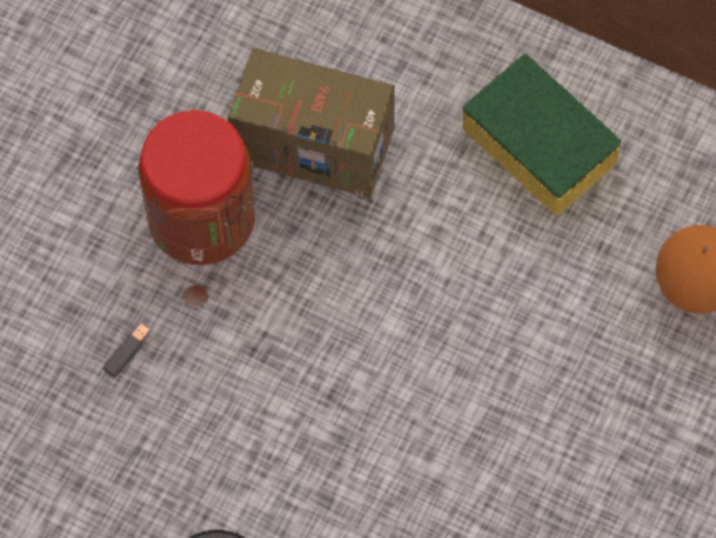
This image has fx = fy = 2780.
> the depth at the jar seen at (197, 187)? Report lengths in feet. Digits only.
6.8
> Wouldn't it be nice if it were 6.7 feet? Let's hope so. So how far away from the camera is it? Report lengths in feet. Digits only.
6.8
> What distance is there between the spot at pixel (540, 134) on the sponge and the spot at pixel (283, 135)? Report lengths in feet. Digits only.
0.7
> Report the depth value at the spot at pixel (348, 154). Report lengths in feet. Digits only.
7
